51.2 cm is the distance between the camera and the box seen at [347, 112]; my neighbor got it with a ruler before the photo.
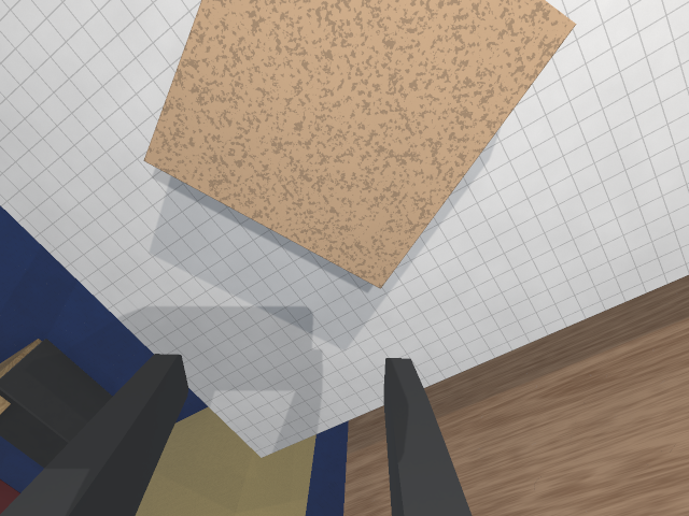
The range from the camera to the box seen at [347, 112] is 51.2 cm.
